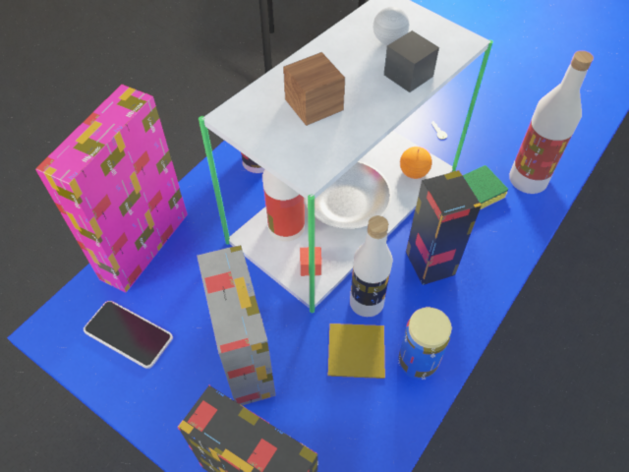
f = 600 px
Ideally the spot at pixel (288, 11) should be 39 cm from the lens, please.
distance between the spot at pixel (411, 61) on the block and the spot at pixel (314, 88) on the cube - 15.2 cm
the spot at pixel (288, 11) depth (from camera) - 265.1 cm
